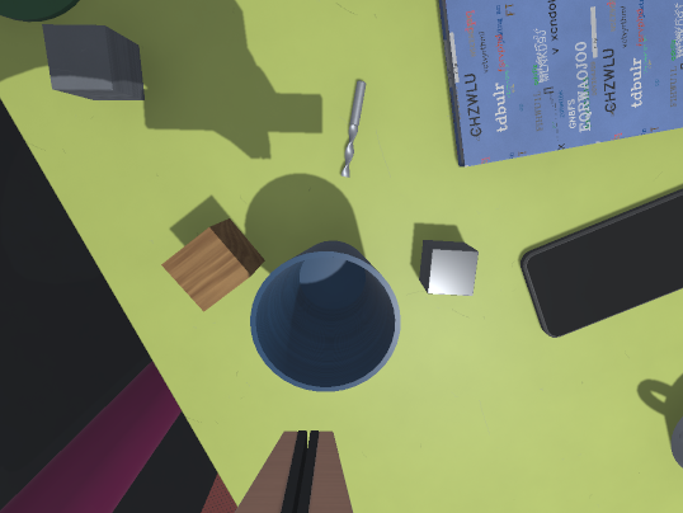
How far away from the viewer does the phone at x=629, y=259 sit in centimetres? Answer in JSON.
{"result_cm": 26.5}
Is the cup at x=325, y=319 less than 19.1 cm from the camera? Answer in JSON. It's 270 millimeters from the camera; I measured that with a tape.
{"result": false}
